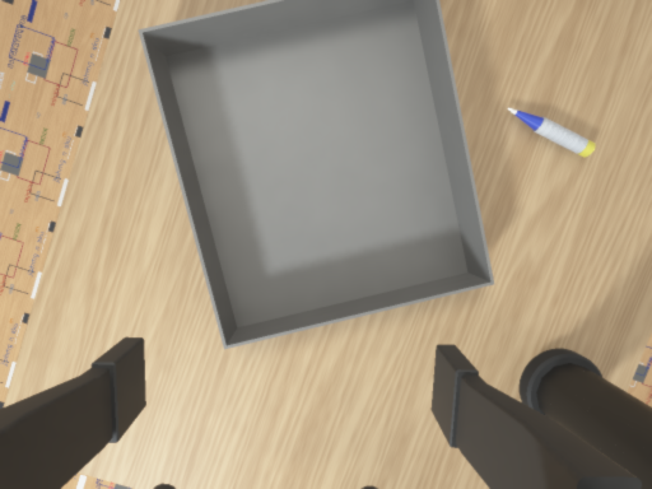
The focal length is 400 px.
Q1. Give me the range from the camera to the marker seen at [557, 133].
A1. 16.8 inches.

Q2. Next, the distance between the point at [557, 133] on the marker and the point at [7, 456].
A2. 19.3 inches.

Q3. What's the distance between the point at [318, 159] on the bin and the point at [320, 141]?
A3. 0.7 inches.

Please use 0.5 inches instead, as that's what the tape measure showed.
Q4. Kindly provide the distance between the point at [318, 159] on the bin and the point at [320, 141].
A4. 0.5 inches.

